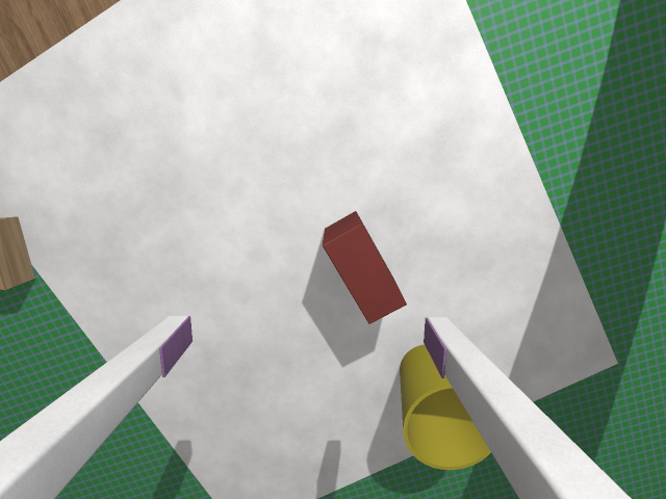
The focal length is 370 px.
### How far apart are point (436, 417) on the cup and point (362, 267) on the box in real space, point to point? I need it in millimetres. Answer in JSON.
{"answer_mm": 167}

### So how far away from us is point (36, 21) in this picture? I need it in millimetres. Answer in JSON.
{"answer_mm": 1082}

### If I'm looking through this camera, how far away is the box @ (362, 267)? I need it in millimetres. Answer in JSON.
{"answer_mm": 260}

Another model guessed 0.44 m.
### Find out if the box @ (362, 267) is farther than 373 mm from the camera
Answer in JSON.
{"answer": false}

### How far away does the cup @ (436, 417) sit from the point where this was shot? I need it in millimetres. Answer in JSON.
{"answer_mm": 327}

